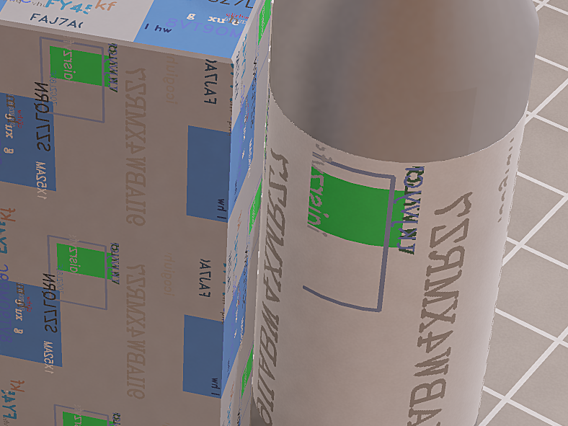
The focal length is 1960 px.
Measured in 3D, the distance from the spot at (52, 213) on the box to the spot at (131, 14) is 0.05 m.
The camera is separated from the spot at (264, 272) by 0.52 m.
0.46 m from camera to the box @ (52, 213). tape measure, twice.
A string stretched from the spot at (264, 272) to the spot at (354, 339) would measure 0.03 m.
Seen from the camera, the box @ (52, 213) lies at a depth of 0.46 m.
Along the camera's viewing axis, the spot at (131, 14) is 0.43 m out.
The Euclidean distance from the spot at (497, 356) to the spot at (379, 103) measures 0.17 m.
